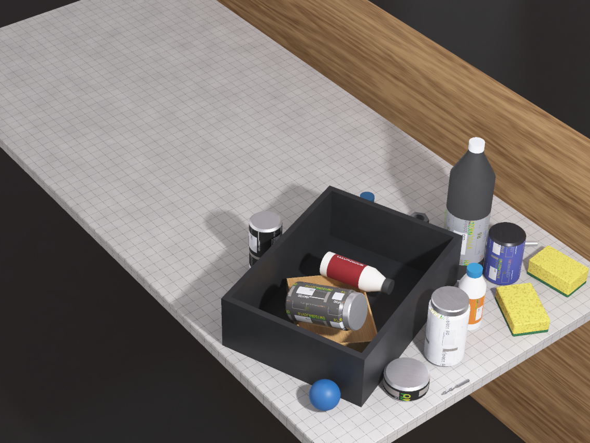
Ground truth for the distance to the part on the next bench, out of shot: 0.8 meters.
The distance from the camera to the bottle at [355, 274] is 2.54 meters.
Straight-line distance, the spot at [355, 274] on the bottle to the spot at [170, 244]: 0.42 meters.
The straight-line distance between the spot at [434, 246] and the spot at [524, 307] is 0.21 meters.
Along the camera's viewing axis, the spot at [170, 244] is 2.72 meters out.
